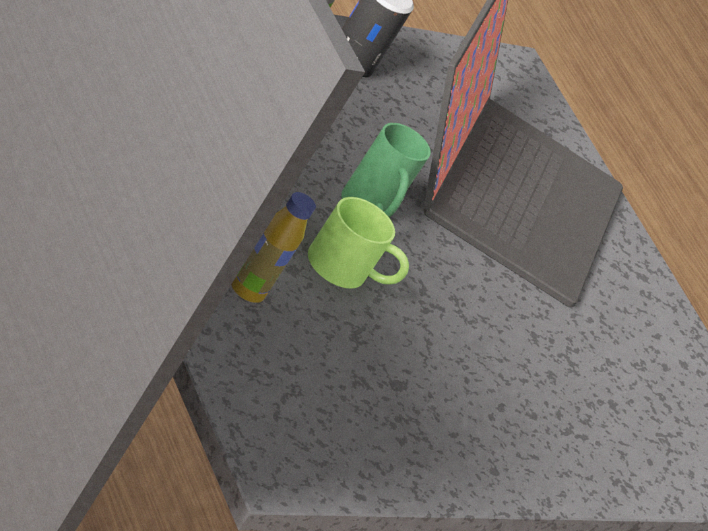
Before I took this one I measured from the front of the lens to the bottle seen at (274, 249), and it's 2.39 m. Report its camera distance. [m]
2.39 m

